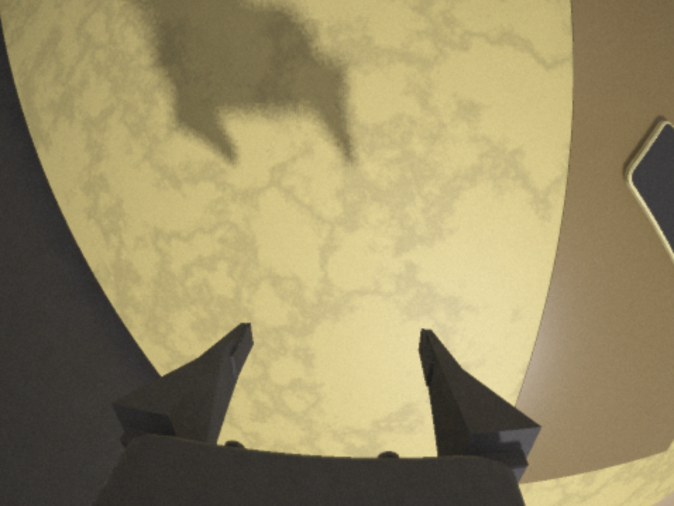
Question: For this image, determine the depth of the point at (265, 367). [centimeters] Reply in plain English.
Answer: Around 27.8 cm.

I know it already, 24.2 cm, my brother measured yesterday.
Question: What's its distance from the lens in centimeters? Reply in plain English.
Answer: The depth is 24.2 cm.

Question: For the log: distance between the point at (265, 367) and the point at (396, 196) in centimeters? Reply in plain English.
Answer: I get 14.8 cm.

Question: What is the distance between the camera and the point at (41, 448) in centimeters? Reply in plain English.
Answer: 14.5 cm.

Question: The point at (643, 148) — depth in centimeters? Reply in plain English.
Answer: It's 16.1 cm away.

